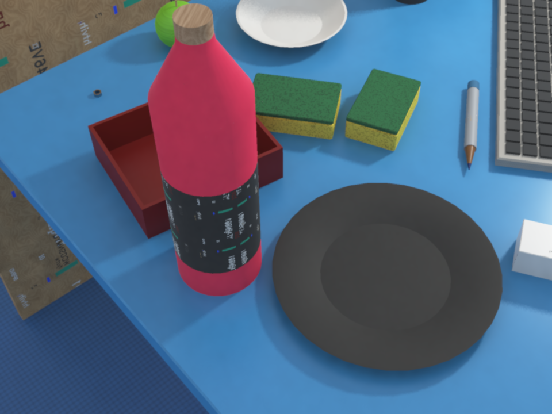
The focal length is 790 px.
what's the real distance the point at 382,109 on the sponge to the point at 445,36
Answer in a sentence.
They're about 208 mm apart.
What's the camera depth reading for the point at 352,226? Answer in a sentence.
That's 847 mm.
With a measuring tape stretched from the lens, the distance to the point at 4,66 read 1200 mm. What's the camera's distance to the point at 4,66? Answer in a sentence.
It's 1200 mm away.
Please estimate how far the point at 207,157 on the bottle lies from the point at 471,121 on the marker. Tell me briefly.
Straight line: 407 mm.
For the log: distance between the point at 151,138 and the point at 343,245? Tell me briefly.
267 mm
